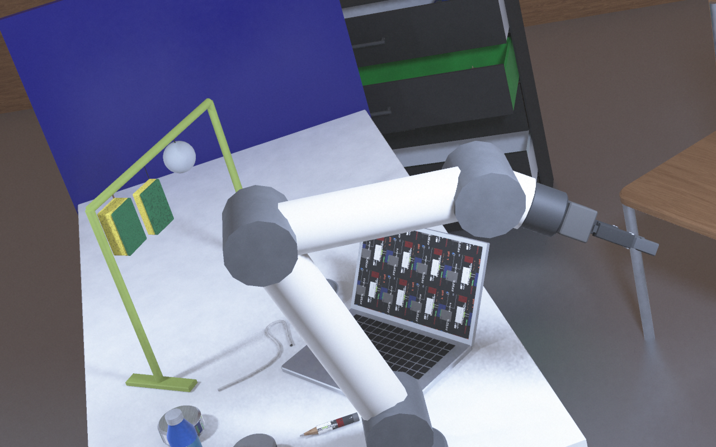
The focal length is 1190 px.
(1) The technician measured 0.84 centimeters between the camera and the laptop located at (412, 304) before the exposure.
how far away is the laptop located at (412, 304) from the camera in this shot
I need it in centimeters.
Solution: About 234 centimeters, going by the photo. Is 0.84 centimeters a typo?
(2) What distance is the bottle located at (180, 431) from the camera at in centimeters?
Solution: Around 206 centimeters.
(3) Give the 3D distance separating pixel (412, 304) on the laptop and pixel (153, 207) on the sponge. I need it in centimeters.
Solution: Around 54 centimeters.
